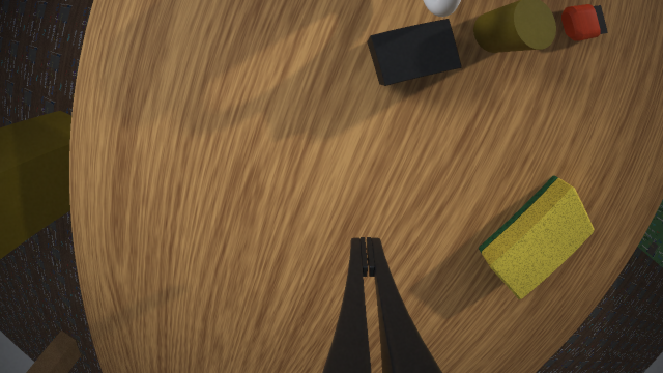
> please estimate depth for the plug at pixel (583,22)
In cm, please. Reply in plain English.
About 14.6 cm.
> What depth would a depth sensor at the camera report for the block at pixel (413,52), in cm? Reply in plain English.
Close to 15.4 cm.
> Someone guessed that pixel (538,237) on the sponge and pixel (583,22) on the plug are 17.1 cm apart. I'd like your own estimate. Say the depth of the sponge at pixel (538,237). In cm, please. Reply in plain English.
Maybe 19.4 cm.
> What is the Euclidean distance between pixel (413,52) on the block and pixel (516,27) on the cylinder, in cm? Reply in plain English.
Looks like 5.9 cm.
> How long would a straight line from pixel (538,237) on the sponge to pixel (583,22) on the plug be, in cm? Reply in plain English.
Around 16.7 cm, point to point.
